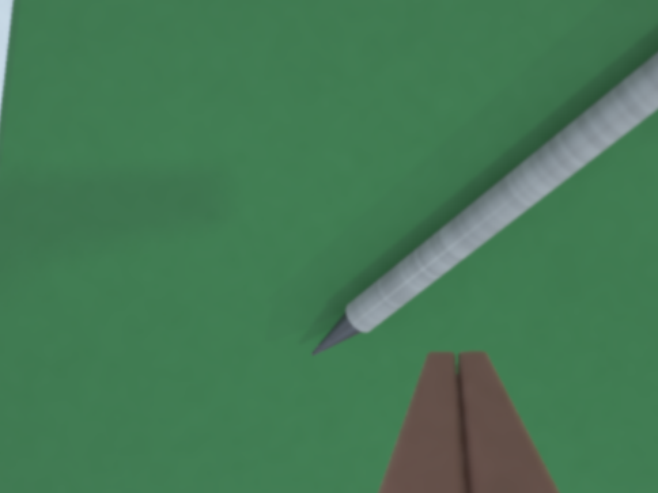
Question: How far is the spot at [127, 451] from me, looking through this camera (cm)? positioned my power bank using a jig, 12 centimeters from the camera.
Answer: roughly 26.4 centimeters

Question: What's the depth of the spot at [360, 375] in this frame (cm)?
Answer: roughly 23.2 centimeters

